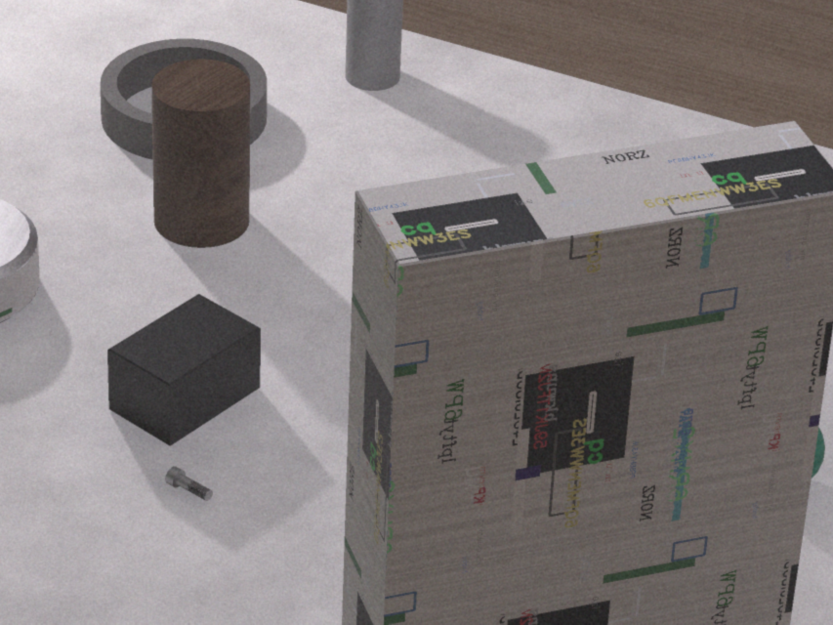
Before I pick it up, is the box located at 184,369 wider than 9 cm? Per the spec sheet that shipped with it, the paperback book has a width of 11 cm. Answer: no
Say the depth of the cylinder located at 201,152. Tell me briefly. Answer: About 157 cm from the camera.
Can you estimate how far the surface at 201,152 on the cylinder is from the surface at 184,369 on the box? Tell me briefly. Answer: roughly 16 cm
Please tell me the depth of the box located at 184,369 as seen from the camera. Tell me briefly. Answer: I'd say 146 cm.
